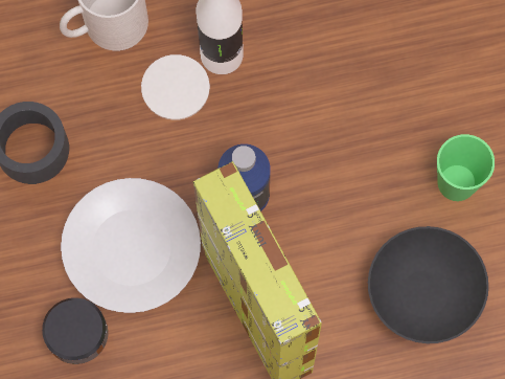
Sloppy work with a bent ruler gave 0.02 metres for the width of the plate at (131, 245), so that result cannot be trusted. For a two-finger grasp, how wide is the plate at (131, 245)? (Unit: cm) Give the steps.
Distance from the camera ≈ 187.4 cm
Endpoints: (82, 294), (179, 197)
Apparent size = √((179 - 82)² + (294 - 197)²) = 137 px
Focal length ≈ 1380 px
Real size = distance from the camera · apparent size / focal length = 187.4 · 137 / 1380 = 18.6 cm
